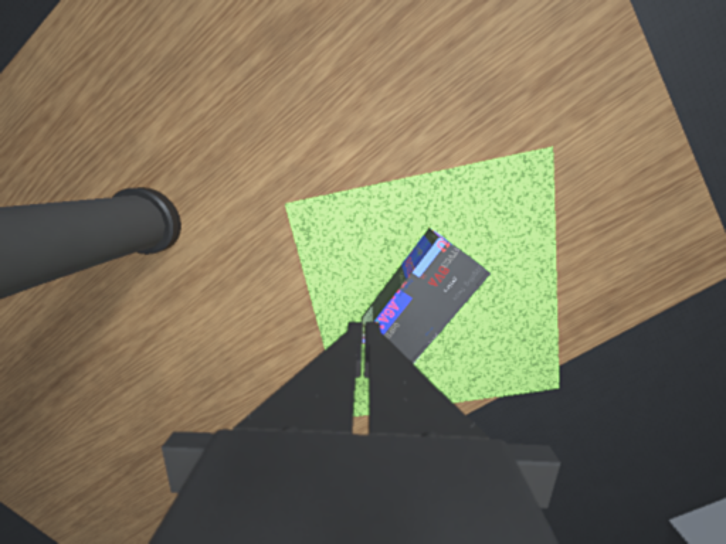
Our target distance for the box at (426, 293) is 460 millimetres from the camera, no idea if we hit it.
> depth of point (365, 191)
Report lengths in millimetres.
Point (365, 191) has a depth from the camera of 404 millimetres.
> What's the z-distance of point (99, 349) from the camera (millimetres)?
The camera depth at point (99, 349) is 495 millimetres.
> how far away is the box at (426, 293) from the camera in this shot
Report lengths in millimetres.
The camera depth at the box at (426, 293) is 368 millimetres.
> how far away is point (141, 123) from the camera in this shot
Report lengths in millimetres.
Relative to the camera, point (141, 123) sits at a depth of 391 millimetres.
